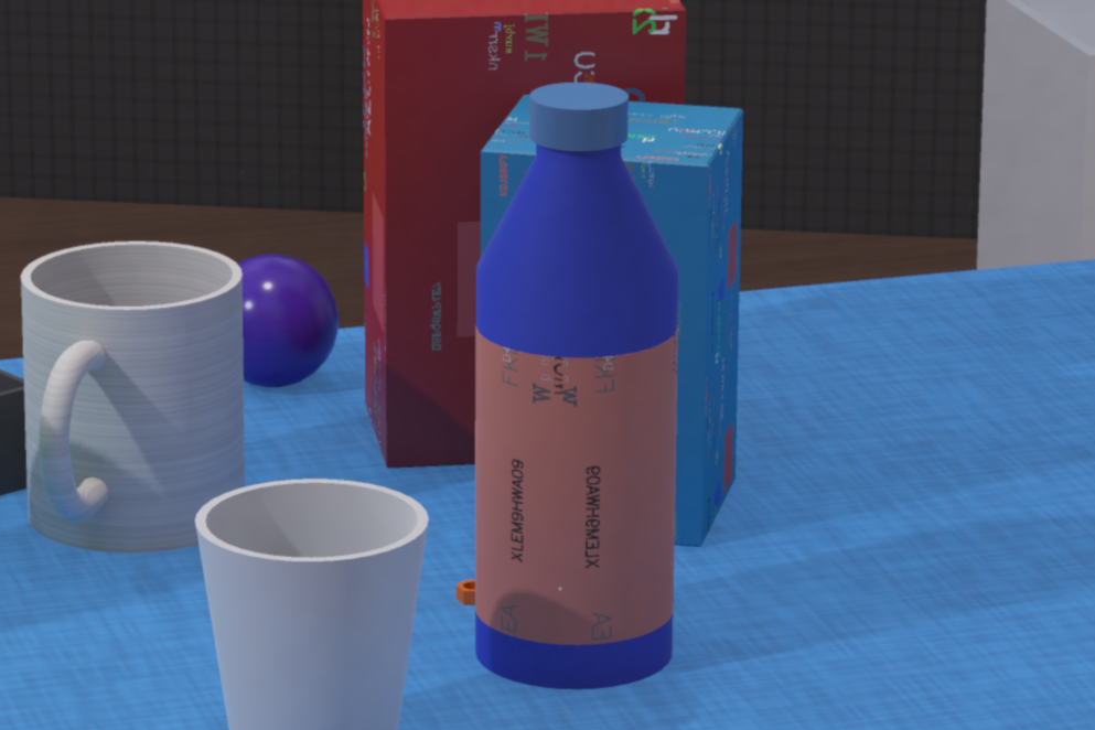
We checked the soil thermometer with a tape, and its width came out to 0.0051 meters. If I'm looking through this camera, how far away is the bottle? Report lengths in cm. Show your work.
Real size ~ 6.2 cm
Endpoints: (475, 385), (676, 385)
Size in pixels = 676 - 475 = 201 px
Focal length ~ 5190 px
Distance = focal length * real size / size in pixels = 5190 * 6.2 / 201 = 160.1 cm
